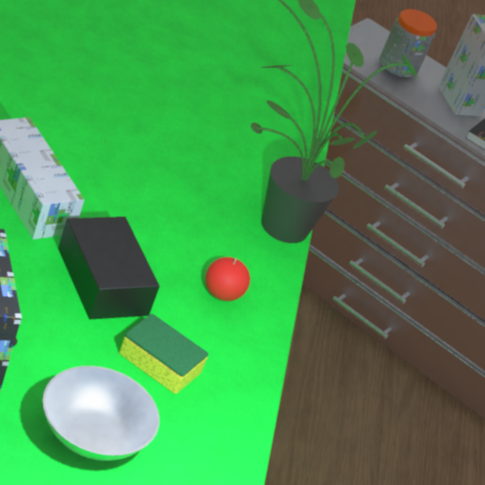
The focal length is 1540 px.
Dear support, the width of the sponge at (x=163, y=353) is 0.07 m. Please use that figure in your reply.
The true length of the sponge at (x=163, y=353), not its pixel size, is 0.1 m.
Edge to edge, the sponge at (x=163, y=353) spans 0.07 m.
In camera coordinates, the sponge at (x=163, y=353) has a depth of 2 m.
